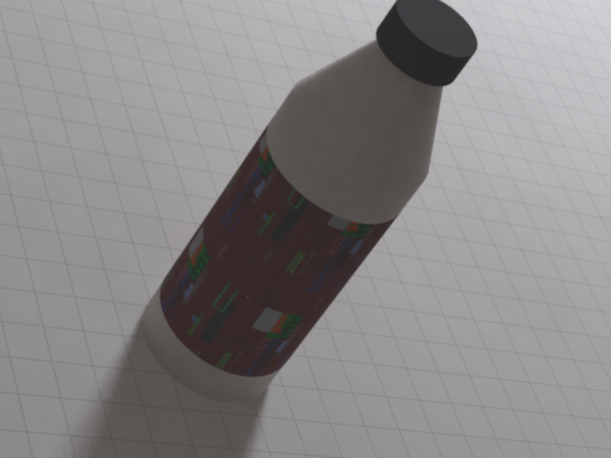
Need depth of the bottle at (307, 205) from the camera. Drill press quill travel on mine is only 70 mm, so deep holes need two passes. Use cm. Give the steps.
True size: about 5.2 cm
Opposite edges: (250, 151), (379, 239)
Size in the image = sqrt((379 - 250)^2 + (239 - 151)^2) = 156 px
Focal length: about 1860 px
Distance = focal length * true size / size in the image = 1860 * 5.2 / 156 = 62.0 cm
